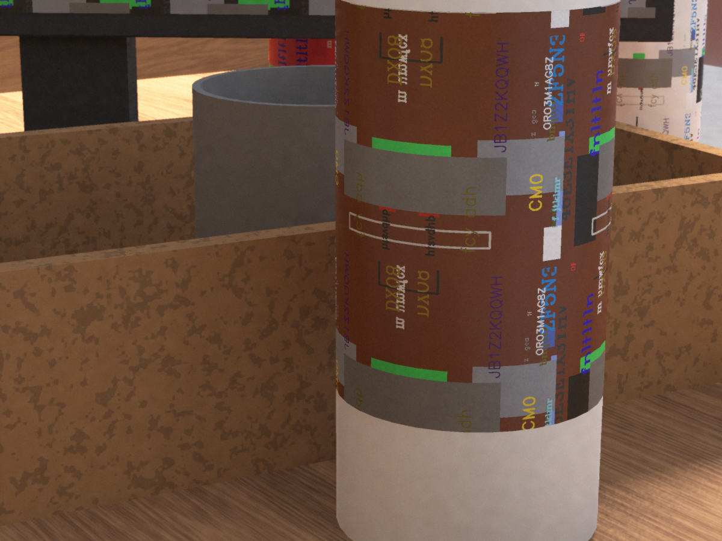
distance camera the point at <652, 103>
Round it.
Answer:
96 cm
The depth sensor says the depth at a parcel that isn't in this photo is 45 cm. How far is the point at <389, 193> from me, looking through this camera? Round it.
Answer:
42 cm
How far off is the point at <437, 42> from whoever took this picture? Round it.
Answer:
41 cm
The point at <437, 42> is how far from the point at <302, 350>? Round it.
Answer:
13 cm
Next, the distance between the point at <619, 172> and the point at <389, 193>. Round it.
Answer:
26 cm
